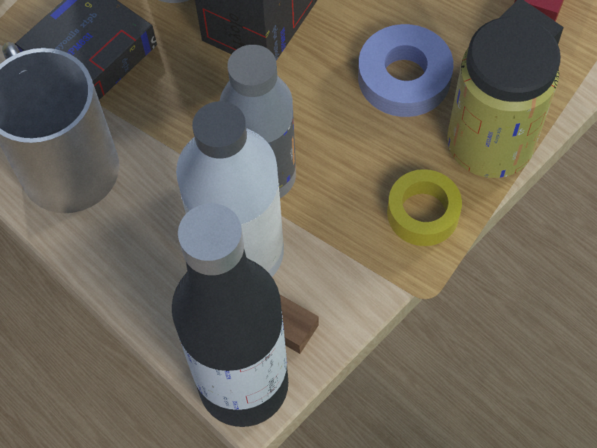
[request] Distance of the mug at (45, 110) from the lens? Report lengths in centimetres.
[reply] 77.2 centimetres
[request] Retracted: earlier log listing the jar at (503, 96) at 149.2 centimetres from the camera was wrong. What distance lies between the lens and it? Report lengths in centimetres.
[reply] 68.1 centimetres
